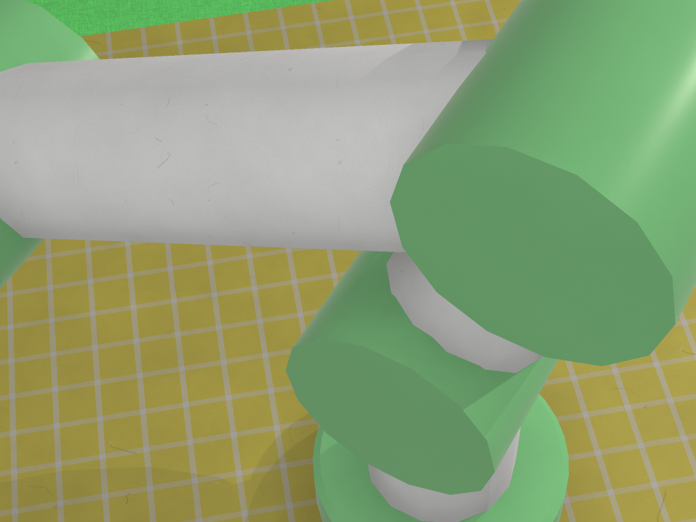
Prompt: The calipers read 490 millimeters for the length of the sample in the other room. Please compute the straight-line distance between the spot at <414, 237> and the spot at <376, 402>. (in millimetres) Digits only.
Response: 132

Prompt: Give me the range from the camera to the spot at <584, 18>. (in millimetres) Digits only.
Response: 452

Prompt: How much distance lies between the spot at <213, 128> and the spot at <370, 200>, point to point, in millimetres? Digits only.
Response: 74

